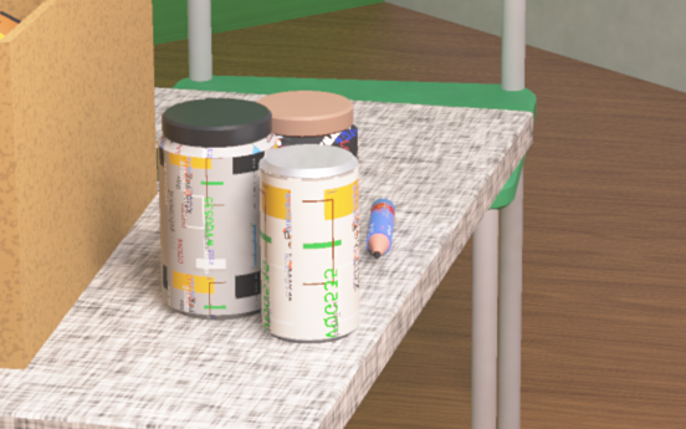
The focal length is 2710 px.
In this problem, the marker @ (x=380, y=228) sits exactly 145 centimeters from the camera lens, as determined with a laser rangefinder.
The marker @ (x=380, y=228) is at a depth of 145 centimeters.
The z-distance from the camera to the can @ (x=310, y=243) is 131 centimeters.
